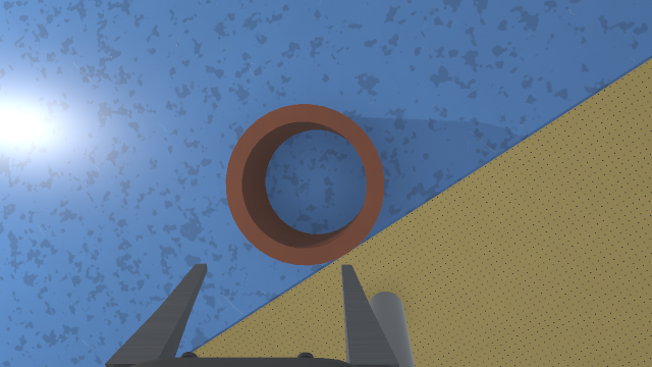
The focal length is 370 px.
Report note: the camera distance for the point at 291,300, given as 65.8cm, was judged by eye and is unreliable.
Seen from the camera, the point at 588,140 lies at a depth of 86.8cm.
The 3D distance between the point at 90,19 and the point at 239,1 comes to 12.2cm.
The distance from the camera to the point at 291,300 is 98.5cm.
